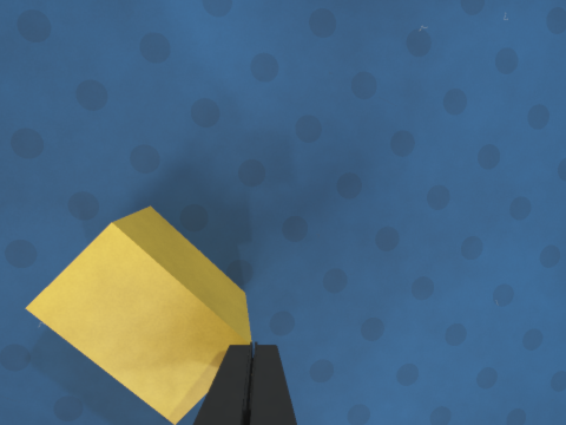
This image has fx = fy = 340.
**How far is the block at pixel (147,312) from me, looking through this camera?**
0.113 m

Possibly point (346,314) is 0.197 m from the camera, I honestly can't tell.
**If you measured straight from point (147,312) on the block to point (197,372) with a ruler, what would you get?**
0.027 m

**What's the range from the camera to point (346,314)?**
0.183 m

